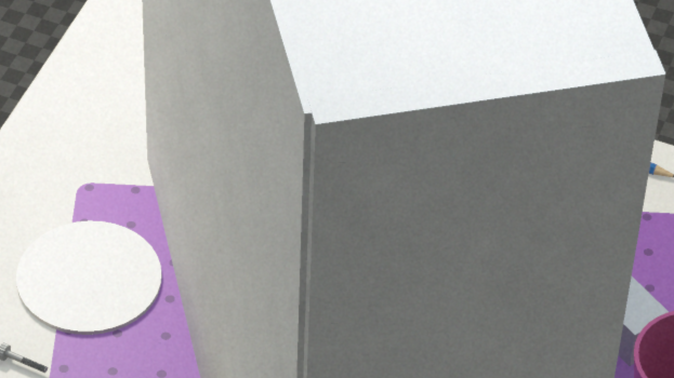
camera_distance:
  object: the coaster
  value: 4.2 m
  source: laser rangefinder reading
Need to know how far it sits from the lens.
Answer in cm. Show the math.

Distance ≈ 420.0 cm (from the question)
There's nothing to calculate: the depth is 420.0 cm.
